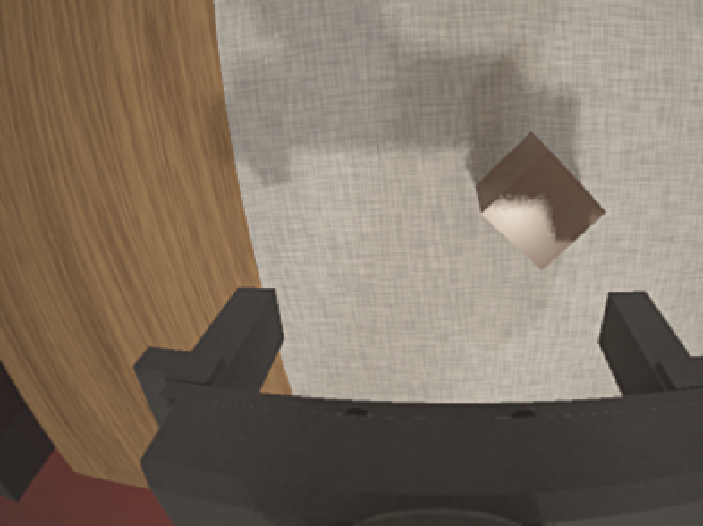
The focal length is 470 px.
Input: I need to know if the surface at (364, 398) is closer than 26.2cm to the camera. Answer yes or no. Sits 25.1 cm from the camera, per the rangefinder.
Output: yes
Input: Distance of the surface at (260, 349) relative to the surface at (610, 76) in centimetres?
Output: about 16.3cm
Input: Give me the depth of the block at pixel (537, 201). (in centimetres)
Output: about 15.2cm
